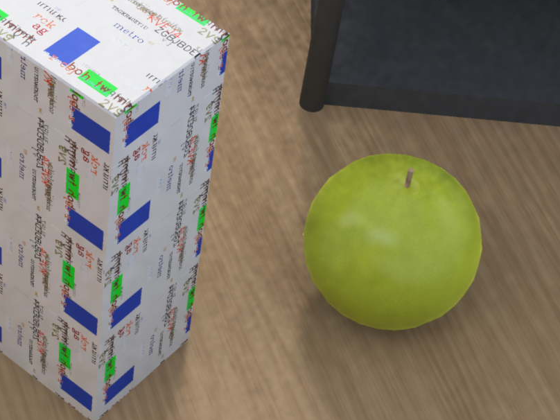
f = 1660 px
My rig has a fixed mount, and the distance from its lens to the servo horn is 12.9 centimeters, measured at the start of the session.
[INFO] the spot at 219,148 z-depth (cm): 82.3
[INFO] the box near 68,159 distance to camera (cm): 60.3
